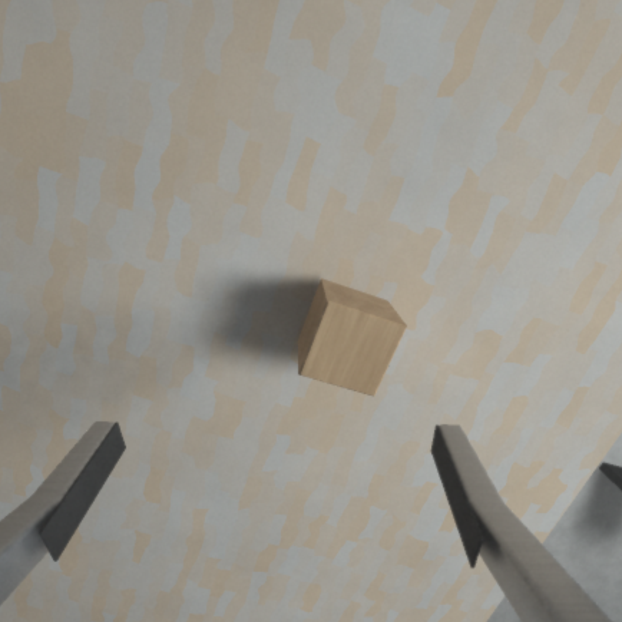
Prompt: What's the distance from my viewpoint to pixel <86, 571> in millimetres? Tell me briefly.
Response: 248 mm from the camera.

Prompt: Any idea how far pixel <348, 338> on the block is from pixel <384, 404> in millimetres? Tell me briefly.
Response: I'd say 76 mm.

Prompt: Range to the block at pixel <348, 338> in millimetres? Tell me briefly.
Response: 156 mm or so.

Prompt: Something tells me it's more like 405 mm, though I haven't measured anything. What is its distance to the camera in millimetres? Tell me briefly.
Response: About 156 mm.

